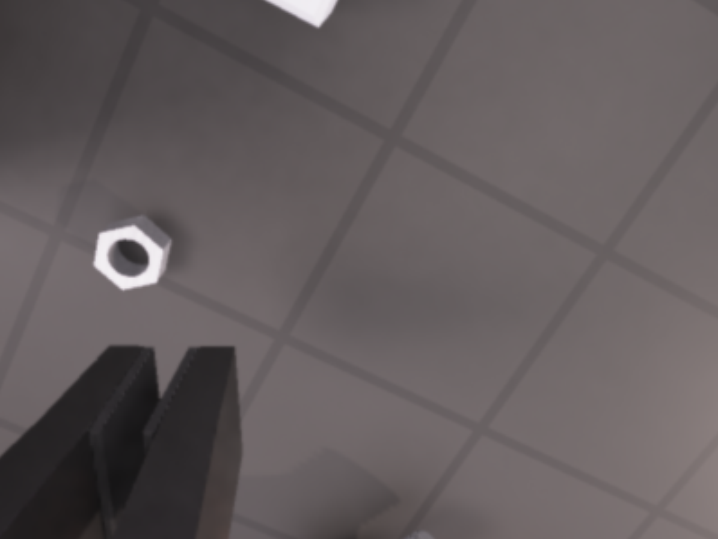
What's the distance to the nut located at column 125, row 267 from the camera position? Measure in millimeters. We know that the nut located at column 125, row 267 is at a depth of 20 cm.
200 millimeters
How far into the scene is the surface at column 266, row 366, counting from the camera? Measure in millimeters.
215 millimeters
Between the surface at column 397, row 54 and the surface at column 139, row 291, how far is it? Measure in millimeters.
92 millimeters
